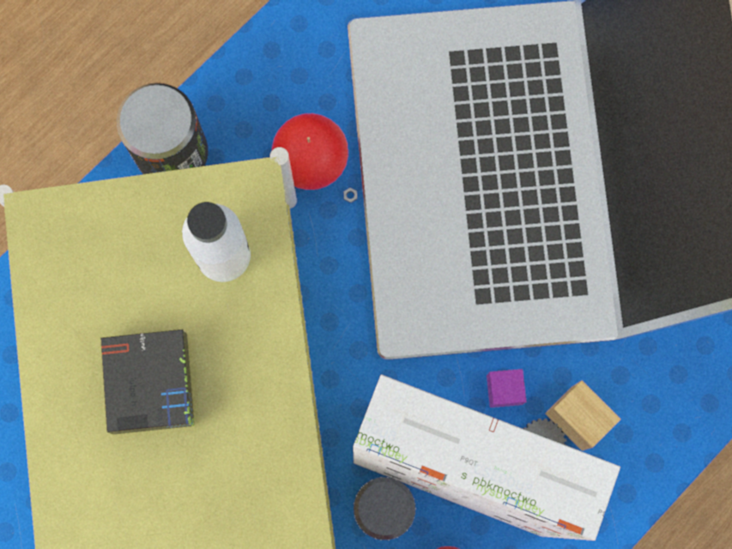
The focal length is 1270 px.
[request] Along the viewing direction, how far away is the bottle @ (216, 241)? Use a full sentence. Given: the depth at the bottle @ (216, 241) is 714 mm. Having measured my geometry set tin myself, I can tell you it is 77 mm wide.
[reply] Seen from the camera, the bottle @ (216, 241) lies at a depth of 714 mm.
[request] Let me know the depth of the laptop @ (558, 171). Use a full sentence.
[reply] The camera sees the laptop @ (558, 171) at a depth of 916 mm.
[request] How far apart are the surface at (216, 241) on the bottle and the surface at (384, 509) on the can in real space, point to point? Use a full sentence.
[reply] The straight-line distance between the surface at (216, 241) on the bottle and the surface at (384, 509) on the can is 202 mm.
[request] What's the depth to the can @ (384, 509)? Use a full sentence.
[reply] The distance between the lens and the can @ (384, 509) is 783 mm.
